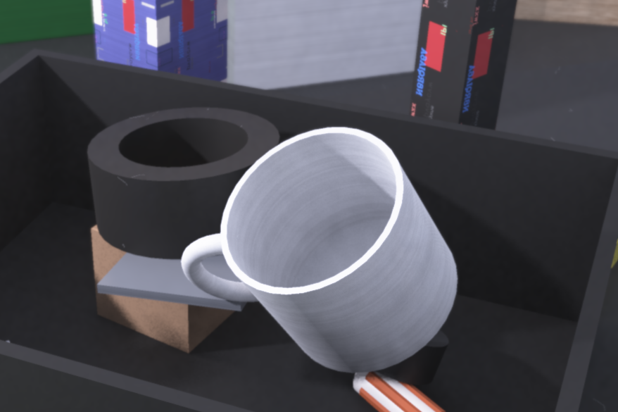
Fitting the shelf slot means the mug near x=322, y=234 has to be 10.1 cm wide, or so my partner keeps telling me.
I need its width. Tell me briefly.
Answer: Something like 11.8 cm.
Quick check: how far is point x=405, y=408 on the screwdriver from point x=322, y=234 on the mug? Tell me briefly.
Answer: That's roughly 10.8 cm.
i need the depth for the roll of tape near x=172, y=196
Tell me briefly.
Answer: It's about 59.2 cm away.
